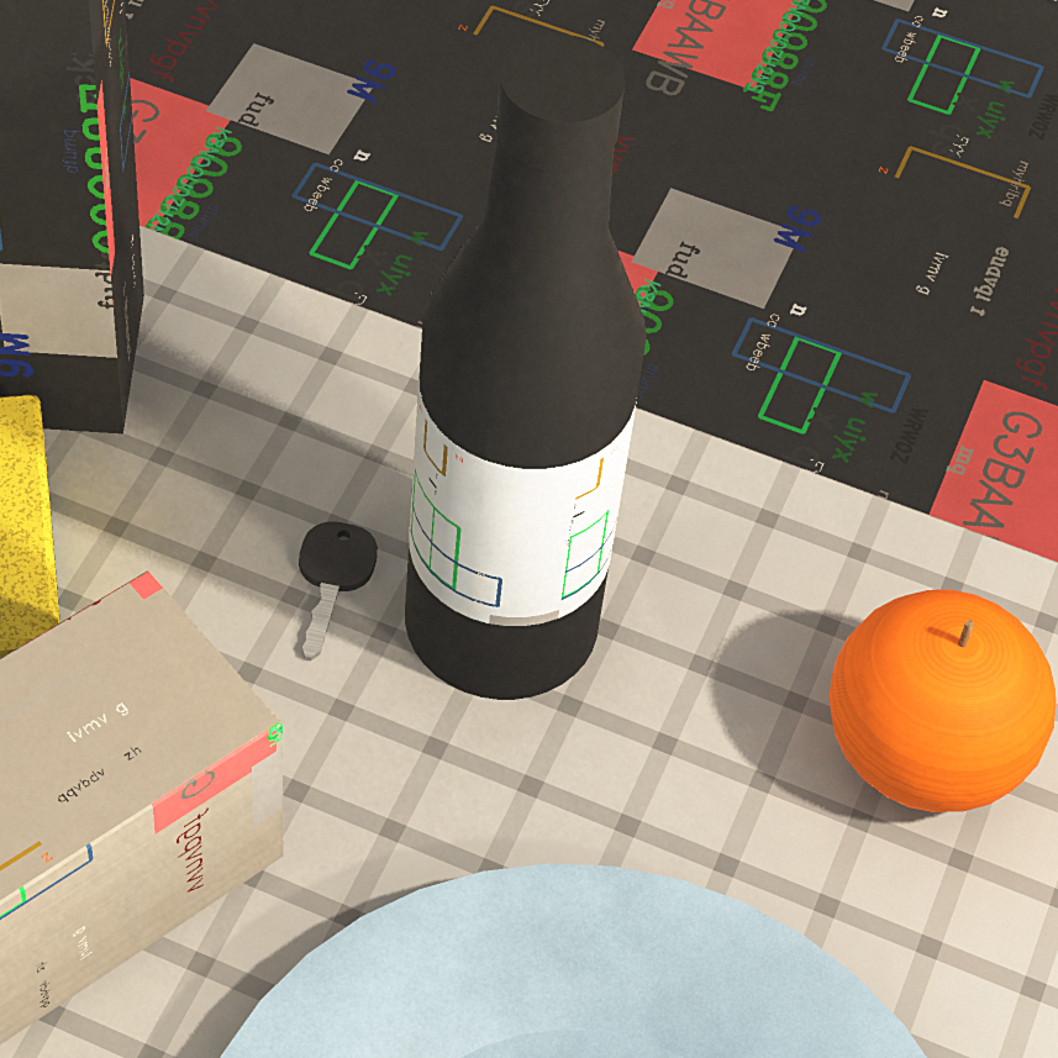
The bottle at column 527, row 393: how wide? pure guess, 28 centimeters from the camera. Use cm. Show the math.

Depth ≈ 70.4 cm
Endpoints: (421, 349), (638, 384)
Span in pixels = √((638 − 421)² + (384 − 349)²) = 220 px
Focal length ≈ 2660 px
Actual span = depth × span in pixels / focal length = 70.4 × 220 / 2660 = 5.8 cm
